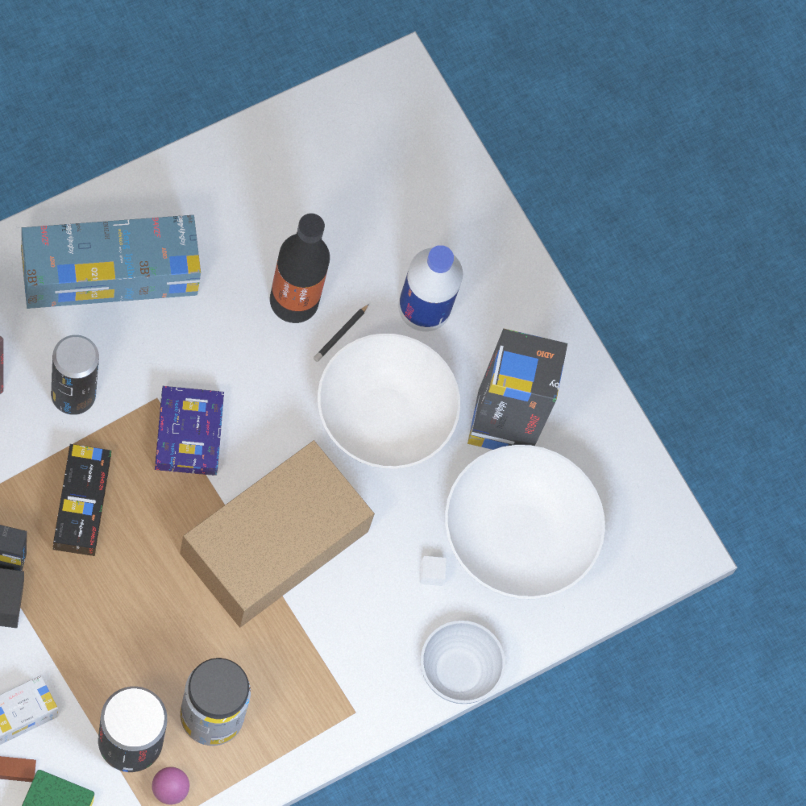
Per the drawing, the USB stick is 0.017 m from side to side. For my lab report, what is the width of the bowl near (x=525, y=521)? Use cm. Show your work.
Distance ≈ 381.9 cm
Edges: (446, 522), (604, 522)
Apparent span = 604 − 446 = 158 px
Focal length ≈ 3260 px
True span = distance × apparent span ÷ focal length = 381.9 × 158 ÷ 3260 = 18.5 cm
